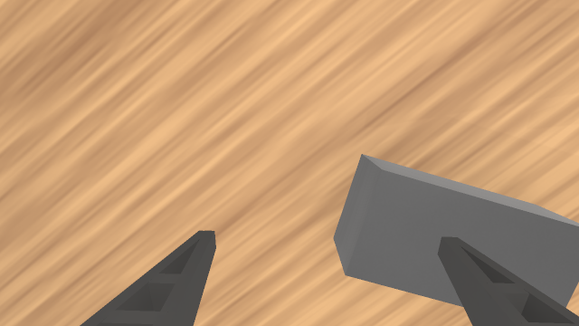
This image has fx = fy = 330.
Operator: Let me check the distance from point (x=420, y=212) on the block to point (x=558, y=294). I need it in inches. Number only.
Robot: 2.5
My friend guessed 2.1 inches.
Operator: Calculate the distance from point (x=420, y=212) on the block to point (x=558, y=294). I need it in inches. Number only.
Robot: 2.5
